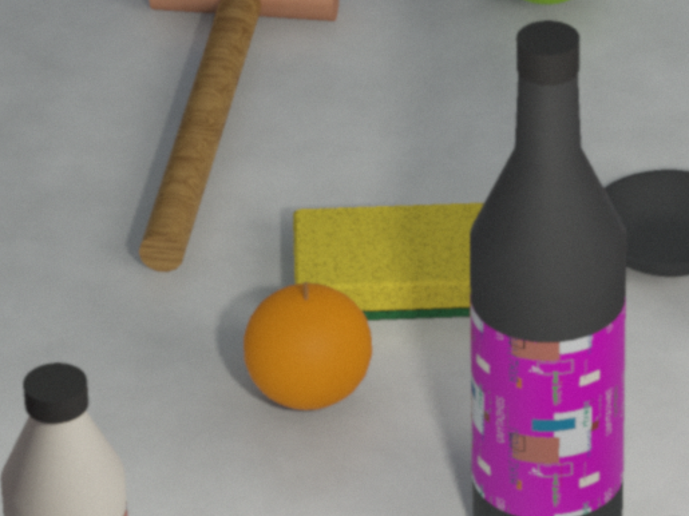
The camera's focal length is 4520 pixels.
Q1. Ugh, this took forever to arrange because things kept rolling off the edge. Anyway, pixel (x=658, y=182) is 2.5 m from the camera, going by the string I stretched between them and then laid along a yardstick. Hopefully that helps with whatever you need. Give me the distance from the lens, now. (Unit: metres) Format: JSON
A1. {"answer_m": 2.5}

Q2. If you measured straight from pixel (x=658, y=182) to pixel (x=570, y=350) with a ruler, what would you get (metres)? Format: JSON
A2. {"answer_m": 0.35}

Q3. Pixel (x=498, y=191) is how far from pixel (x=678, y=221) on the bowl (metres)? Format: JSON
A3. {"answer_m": 0.36}

